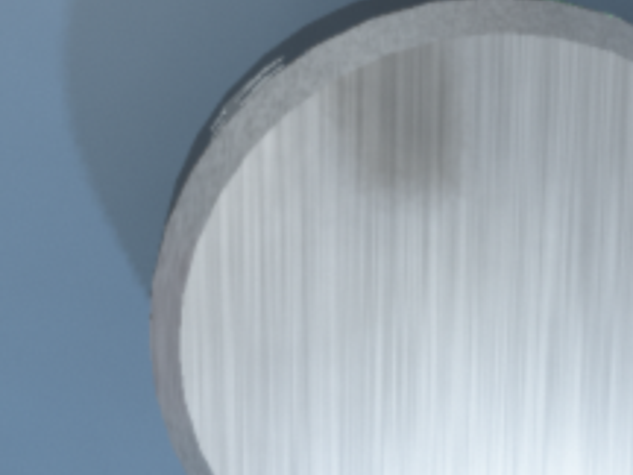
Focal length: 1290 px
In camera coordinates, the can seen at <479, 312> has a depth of 16.1 centimeters.
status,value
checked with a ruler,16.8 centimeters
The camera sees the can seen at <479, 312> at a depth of 16.8 centimeters.
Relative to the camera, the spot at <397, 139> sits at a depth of 16.2 centimeters.
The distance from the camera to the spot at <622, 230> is 16.6 centimeters.
